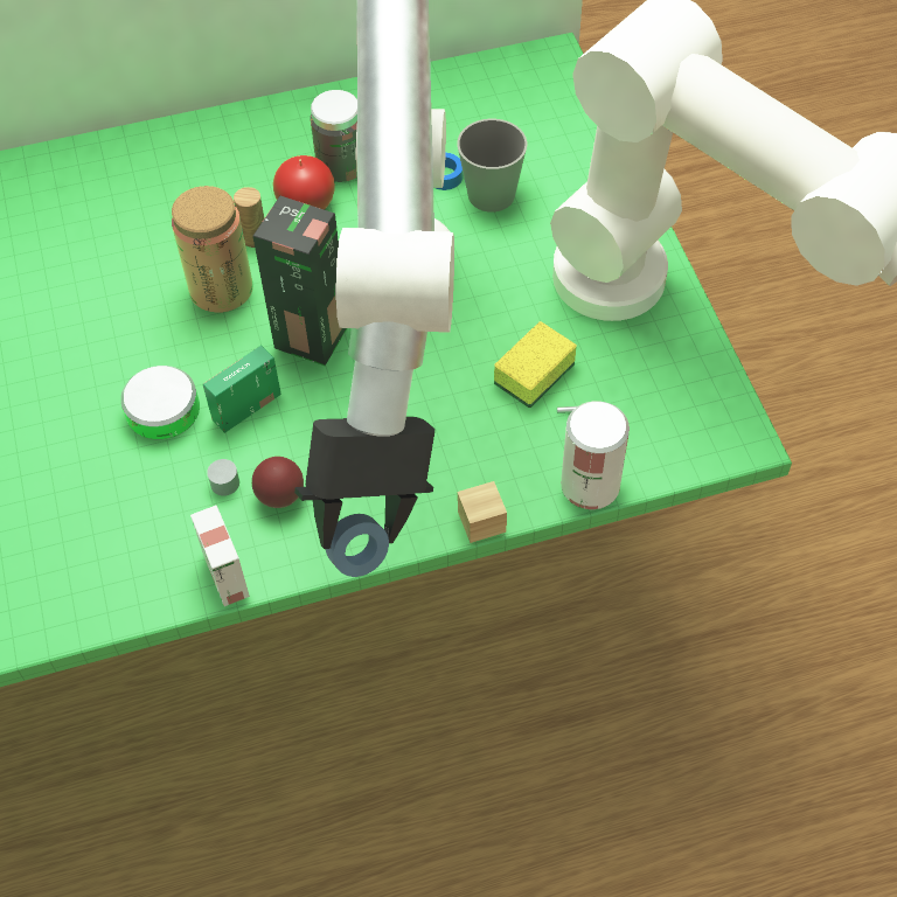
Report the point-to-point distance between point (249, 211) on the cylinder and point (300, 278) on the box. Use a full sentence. The straight-line distance between point (249, 211) on the cylinder and point (300, 278) on the box is 0.22 metres.
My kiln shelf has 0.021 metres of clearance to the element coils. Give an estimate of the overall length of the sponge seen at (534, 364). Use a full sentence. The longest visible dimension of the sponge seen at (534, 364) is 0.09 metres.
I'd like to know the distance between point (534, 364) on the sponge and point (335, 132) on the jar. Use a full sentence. The segment joining point (534, 364) on the sponge and point (335, 132) on the jar has a length of 0.4 metres.
